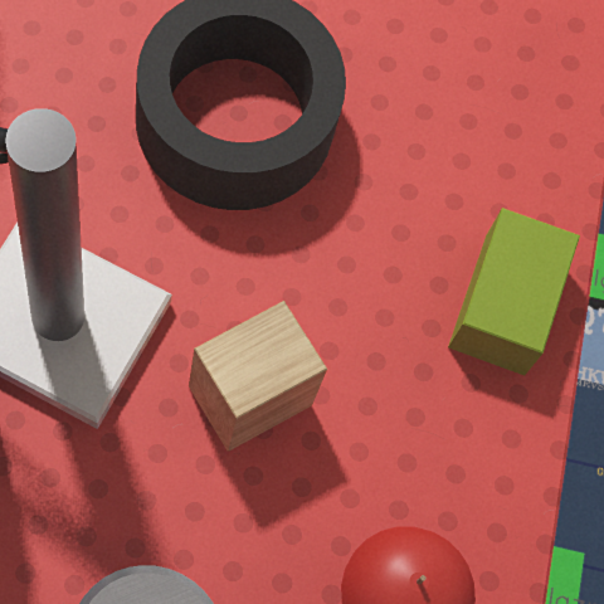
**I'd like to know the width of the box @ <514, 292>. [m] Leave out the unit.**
0.044

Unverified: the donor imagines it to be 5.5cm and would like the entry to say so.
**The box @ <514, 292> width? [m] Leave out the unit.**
0.044

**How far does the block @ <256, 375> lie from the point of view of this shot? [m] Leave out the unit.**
0.745

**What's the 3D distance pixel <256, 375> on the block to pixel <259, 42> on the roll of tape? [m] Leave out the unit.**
0.209

